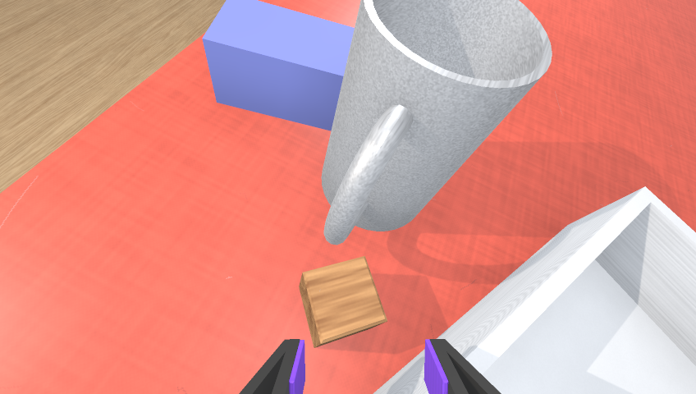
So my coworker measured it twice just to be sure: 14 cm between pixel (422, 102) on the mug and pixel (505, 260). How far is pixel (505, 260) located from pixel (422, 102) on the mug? 14 cm.
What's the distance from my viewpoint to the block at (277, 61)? 17.6 cm.
